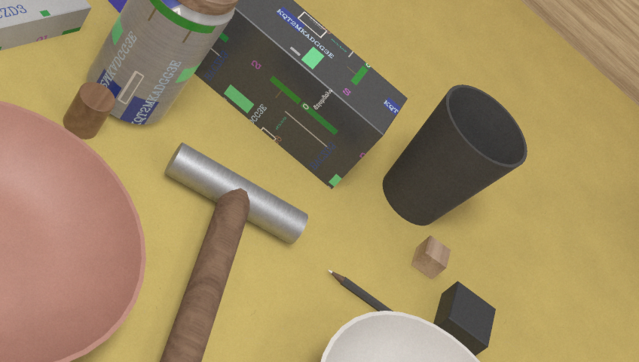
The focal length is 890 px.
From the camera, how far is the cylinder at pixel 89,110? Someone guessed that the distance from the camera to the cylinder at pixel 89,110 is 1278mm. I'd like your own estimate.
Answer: about 615mm
